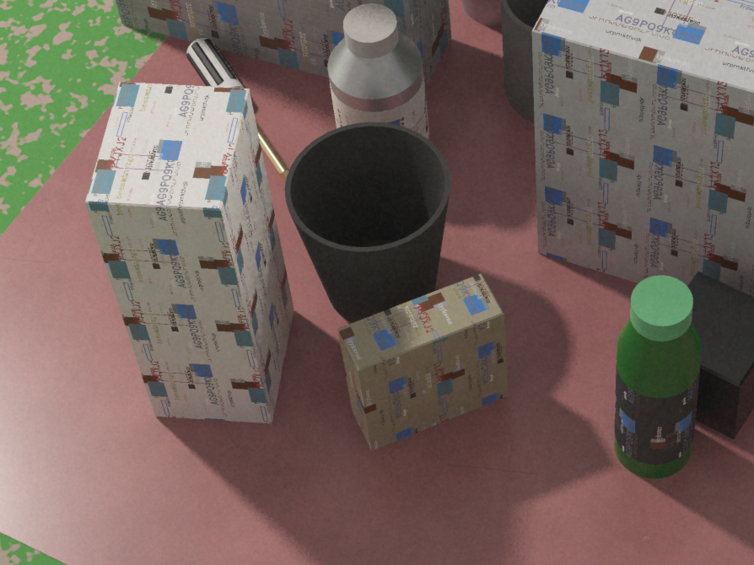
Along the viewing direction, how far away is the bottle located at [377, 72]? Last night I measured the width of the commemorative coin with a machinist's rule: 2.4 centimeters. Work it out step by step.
Real size ≈ 5.4 cm
Endpoints: (328, 78), (423, 69)
Size in the image = √((423 - 328)² + (78 - 69)²) = 95 px
Focal length ≈ 1930 px
Distance = focal length · real size / size in the image = 1930 · 5.4 / 95 = 109.7 cm
